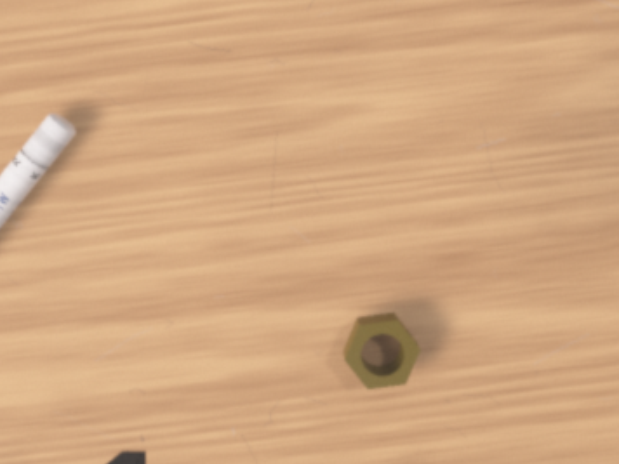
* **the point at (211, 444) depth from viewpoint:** 245 mm.
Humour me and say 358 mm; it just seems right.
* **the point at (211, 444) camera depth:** 245 mm.
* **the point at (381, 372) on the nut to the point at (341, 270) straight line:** 32 mm.
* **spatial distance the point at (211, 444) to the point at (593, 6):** 172 mm.
